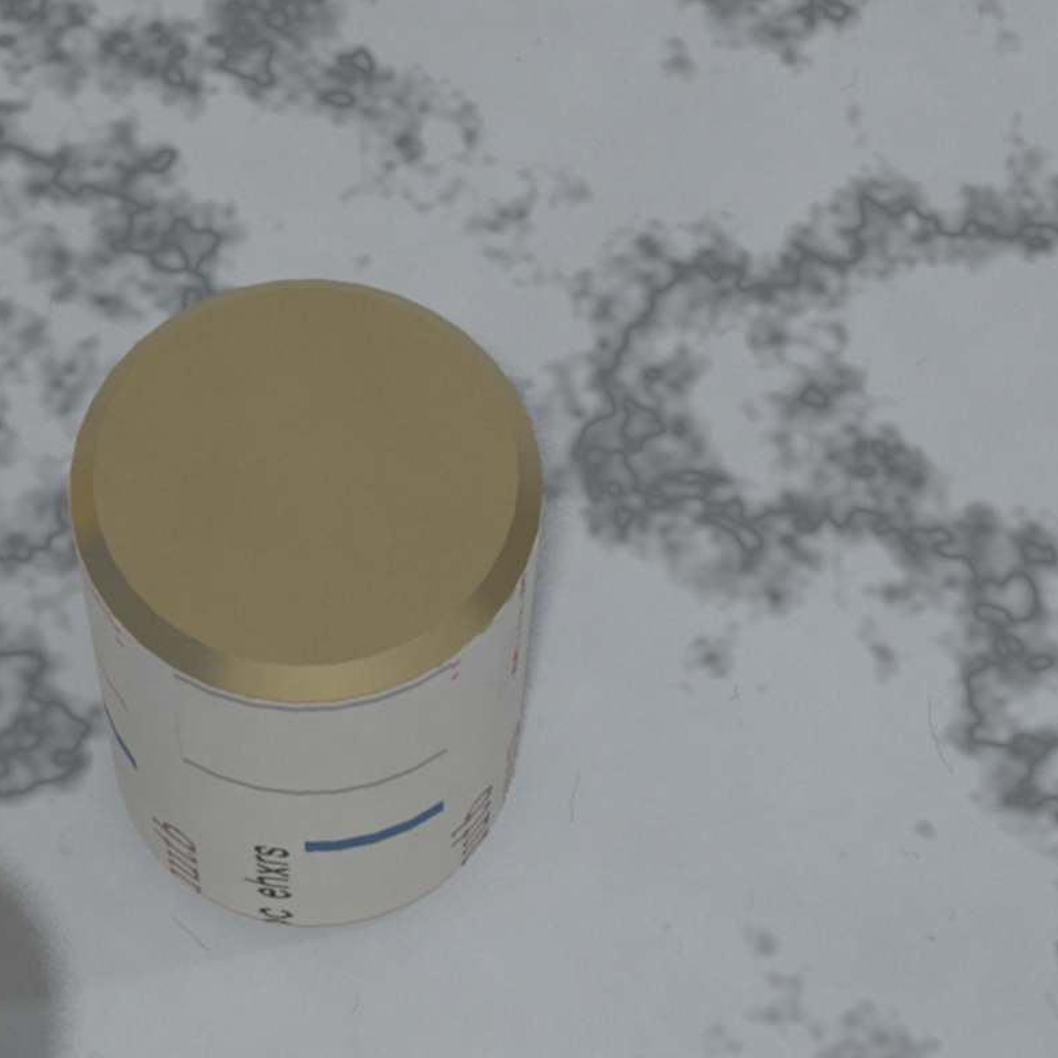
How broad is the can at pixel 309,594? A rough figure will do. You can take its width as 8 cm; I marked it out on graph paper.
8 cm

